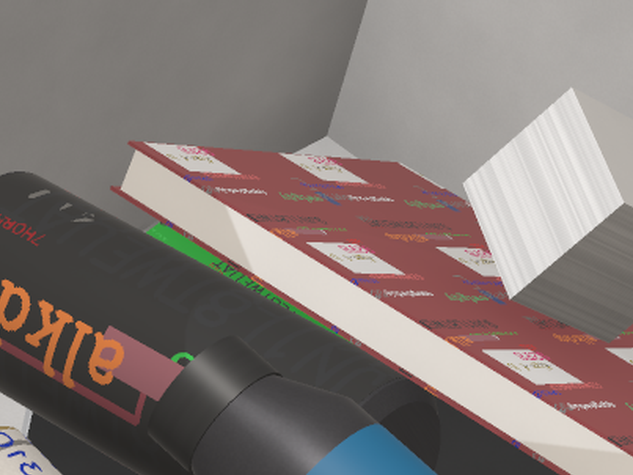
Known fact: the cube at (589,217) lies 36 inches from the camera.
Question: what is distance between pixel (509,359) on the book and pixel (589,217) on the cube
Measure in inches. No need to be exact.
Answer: Around 2 inches.

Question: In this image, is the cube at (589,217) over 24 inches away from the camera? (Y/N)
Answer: Y.

